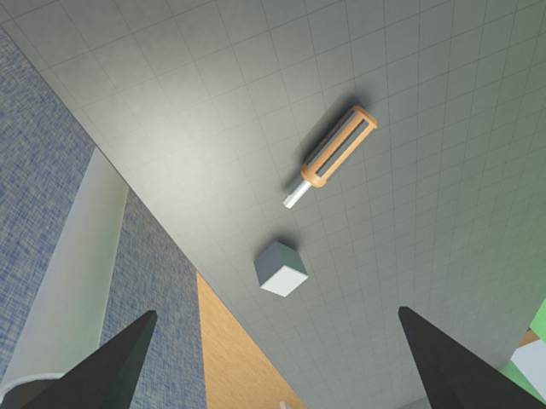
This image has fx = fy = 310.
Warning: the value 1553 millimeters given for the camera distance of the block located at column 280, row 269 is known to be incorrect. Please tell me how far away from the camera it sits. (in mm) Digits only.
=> 298
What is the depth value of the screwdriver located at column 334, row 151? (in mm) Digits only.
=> 243
